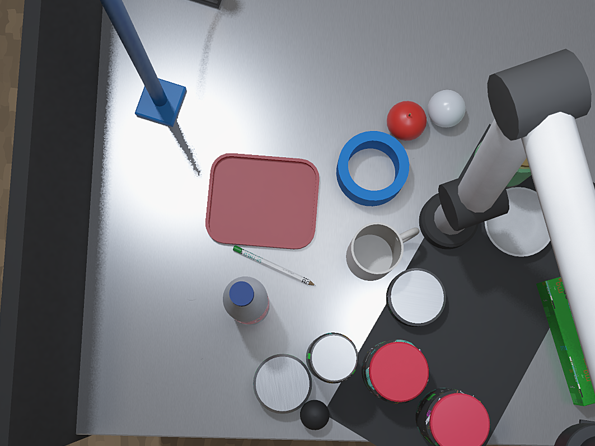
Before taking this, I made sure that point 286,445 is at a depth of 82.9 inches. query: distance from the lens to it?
82.9 inches
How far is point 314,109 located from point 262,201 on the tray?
approx. 6.5 inches
